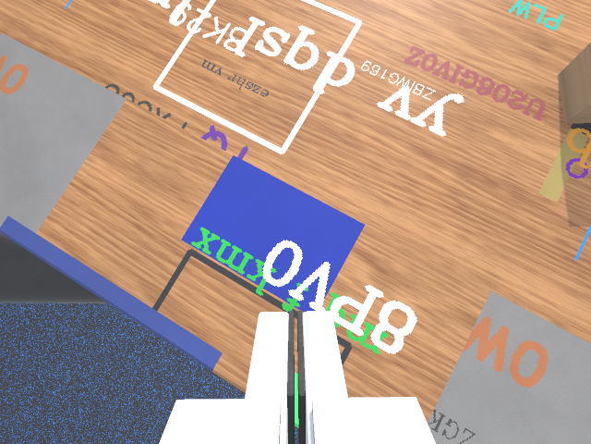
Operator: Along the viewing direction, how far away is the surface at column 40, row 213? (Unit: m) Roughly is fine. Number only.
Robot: 0.23
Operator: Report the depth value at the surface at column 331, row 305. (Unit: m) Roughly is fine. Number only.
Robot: 0.2
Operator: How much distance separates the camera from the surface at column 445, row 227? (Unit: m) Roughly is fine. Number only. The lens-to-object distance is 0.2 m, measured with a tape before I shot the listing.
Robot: 0.2
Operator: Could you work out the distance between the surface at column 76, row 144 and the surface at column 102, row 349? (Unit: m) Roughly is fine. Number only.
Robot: 0.9
